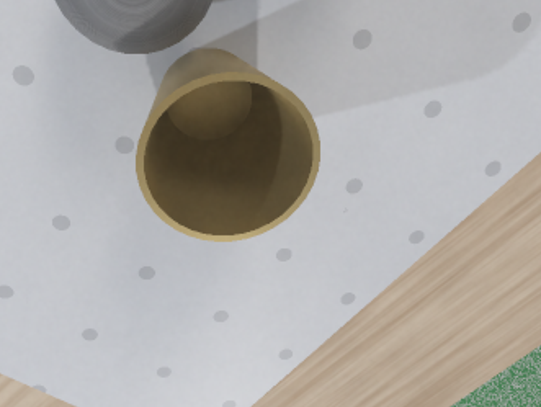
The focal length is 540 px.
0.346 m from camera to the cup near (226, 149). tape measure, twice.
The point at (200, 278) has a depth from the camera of 0.418 m.
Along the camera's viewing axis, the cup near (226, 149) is 0.346 m out.
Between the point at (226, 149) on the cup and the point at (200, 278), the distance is 0.121 m.
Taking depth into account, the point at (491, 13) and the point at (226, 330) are 0.302 m apart.
